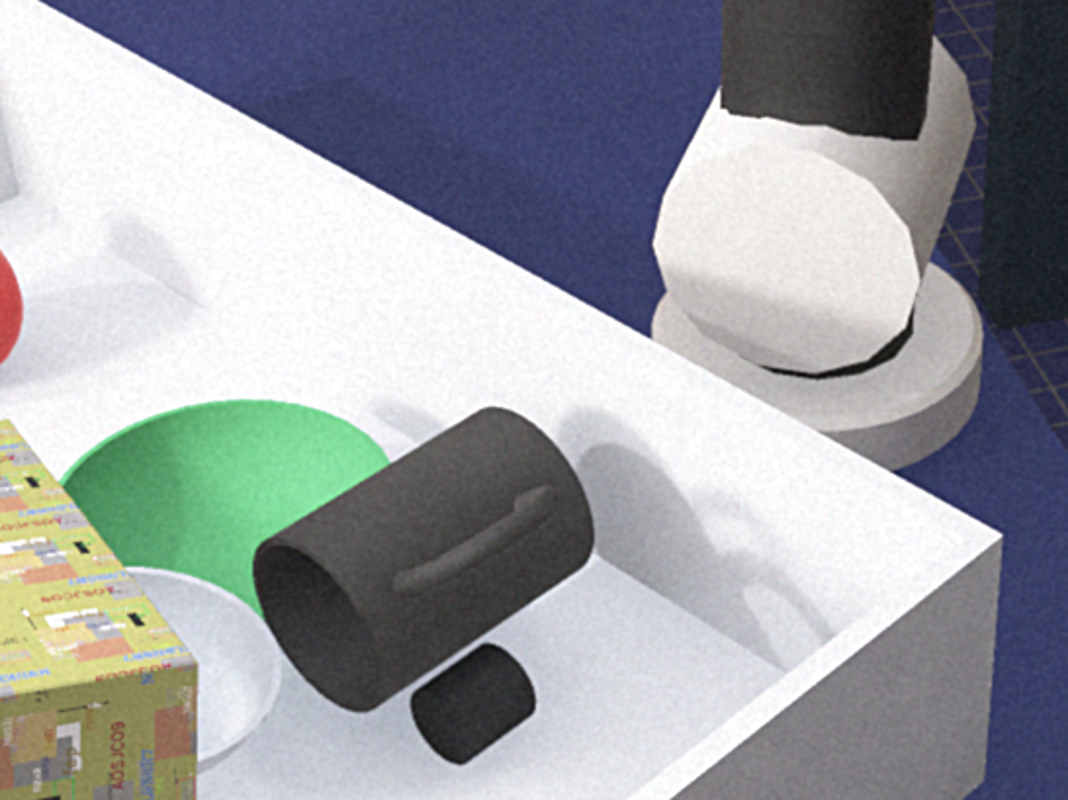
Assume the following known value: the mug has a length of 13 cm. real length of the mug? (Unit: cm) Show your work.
True span = 13.0 cm (as stated)
So the length is 13.0 cm.
